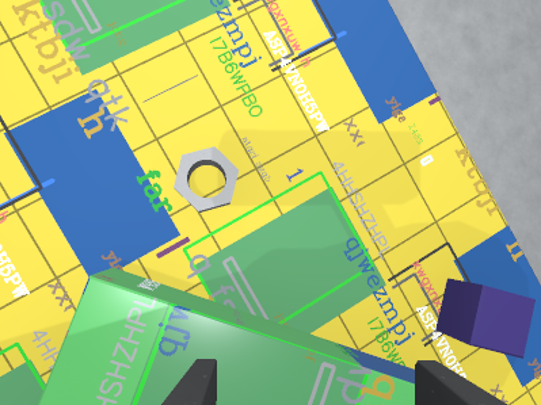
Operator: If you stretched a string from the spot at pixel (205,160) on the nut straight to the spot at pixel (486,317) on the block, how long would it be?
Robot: 5.6 in
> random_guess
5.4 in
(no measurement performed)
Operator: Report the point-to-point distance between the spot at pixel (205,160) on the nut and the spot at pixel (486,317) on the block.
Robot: 5.6 in
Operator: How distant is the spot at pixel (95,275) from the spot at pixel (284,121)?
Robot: 4.3 in
